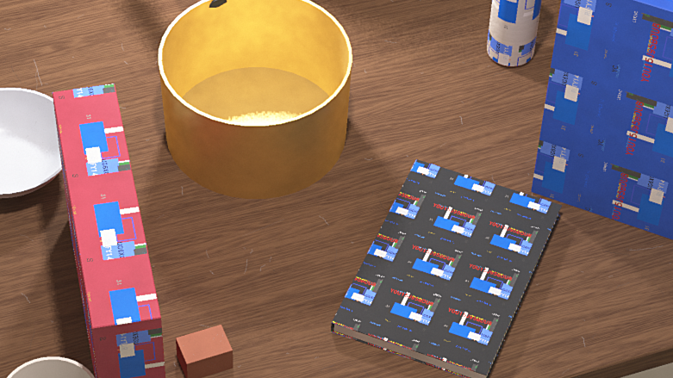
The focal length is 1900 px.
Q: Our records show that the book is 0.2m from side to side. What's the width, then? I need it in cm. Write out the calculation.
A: Real size: about 20.0 cm (from the question)
Answer: 20.0 cm
